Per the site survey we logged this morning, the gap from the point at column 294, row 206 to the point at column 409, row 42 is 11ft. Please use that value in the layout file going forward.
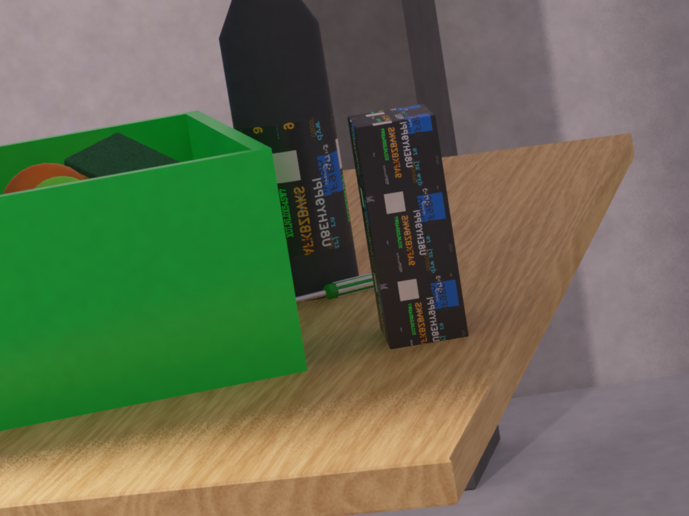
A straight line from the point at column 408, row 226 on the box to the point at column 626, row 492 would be 12ft long.
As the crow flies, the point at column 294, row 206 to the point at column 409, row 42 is 11ft.
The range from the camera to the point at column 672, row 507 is 19ft.
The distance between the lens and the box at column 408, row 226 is 8ft.
